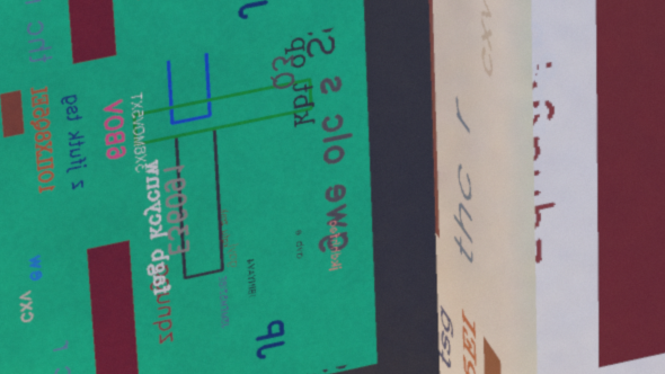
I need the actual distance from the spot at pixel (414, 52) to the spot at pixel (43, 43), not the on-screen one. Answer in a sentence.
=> My estimate is 5 cm.
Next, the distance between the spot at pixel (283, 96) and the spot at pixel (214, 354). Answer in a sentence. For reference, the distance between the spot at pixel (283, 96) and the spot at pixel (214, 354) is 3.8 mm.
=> 3.8 mm can't be right. It looks like about 3.8 cm.
